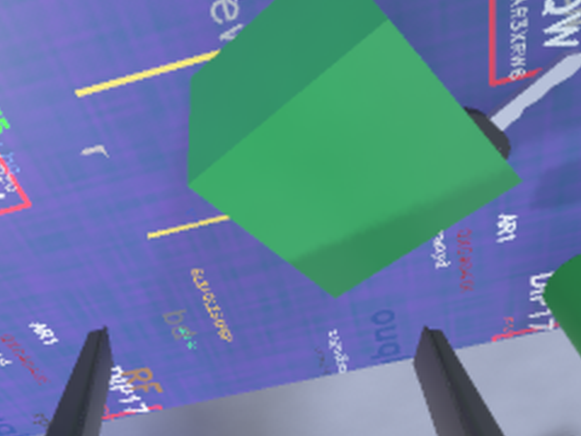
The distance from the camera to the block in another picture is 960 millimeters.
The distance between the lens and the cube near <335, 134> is 98 millimeters.
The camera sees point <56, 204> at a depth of 156 millimeters.
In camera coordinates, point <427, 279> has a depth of 199 millimeters.
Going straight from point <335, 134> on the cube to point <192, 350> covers 136 millimeters.
